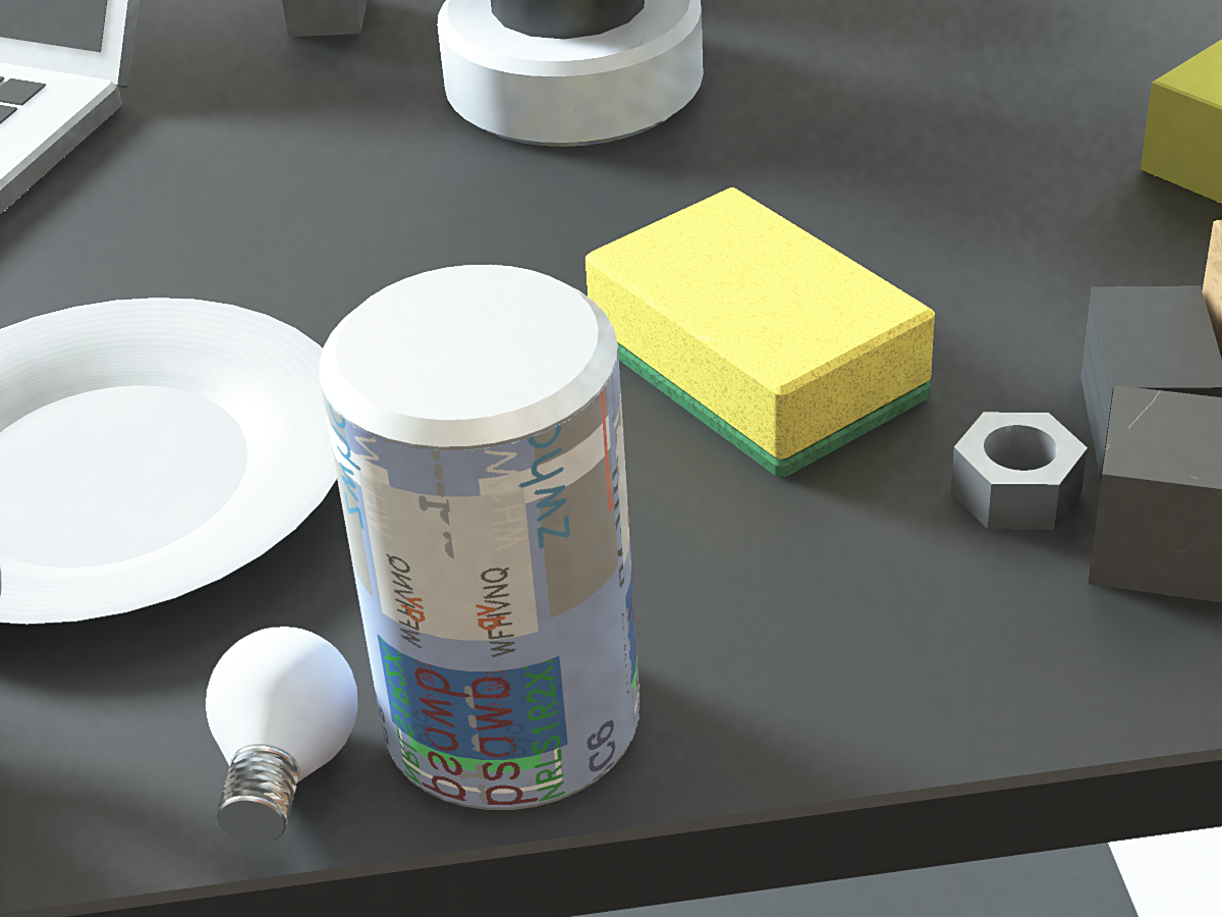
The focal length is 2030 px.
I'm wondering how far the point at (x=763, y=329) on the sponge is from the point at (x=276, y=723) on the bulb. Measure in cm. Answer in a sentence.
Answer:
Going straight from the point at (x=276, y=723) on the bulb to the point at (x=763, y=329) on the sponge covers 19.4 cm.
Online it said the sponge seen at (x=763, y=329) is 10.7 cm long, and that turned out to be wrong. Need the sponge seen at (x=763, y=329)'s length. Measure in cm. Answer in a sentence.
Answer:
Along its longest axis, the sponge seen at (x=763, y=329) measures 10 cm.
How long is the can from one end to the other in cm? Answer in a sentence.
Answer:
The overall length of the can works out to 13.3 cm.
